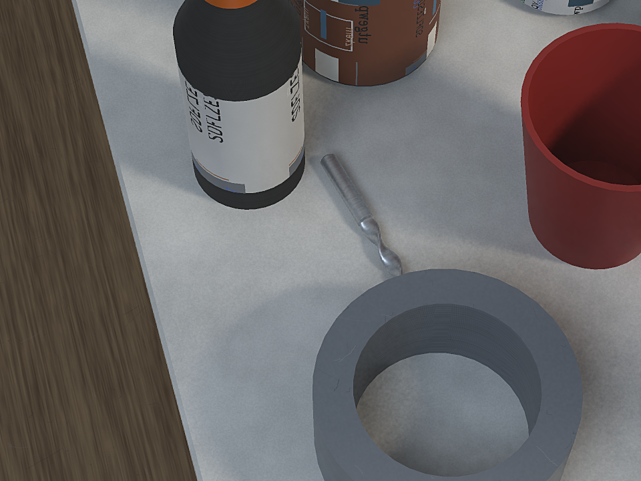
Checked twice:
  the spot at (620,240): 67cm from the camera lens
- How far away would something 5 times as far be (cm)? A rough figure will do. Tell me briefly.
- That comes to 335cm.
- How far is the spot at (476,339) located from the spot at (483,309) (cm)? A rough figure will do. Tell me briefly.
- Straight line: 3cm.
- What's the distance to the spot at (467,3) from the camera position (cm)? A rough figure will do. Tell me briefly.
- It's 78cm away.
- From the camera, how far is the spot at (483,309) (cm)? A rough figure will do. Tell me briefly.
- 64cm.
